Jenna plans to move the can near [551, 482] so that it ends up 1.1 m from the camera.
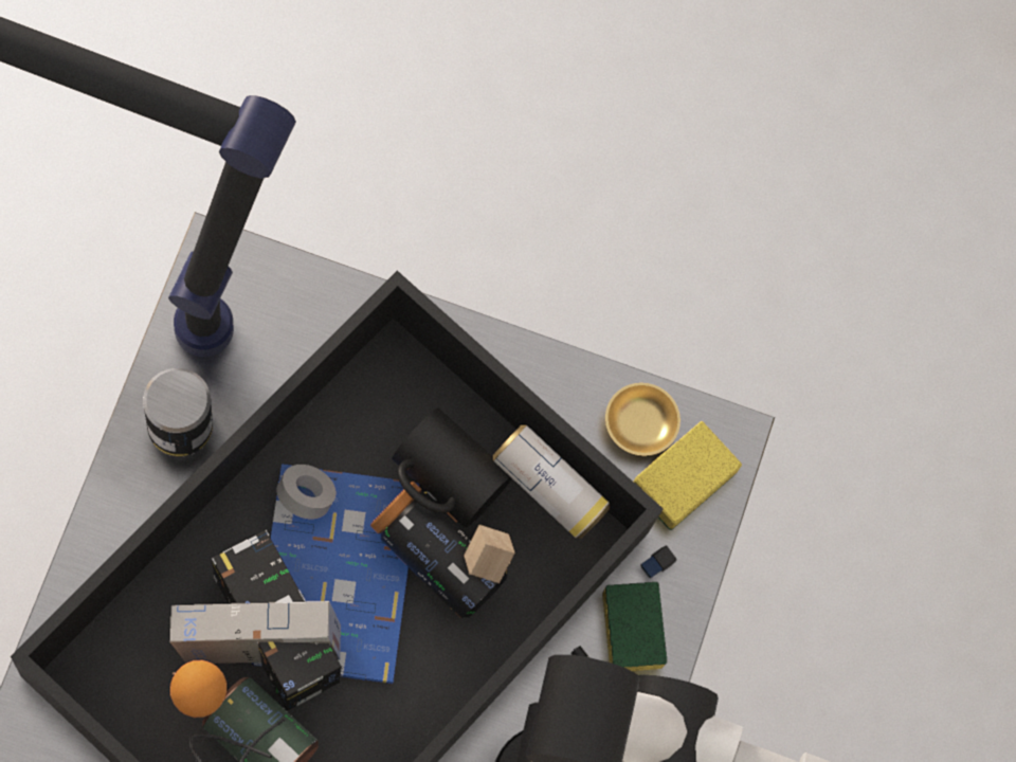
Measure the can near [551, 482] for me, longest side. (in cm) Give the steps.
Distance ≈ 279.3 cm
Endpoints: (507, 440), (595, 523)
Size in the image = √((595 - 507)² + (523 - 440)²) = 121 px
Focal length ≈ 2550 px
Real size = distance · size in the image / focal length = 279.3 · 121 / 2550 = 13.3 cm
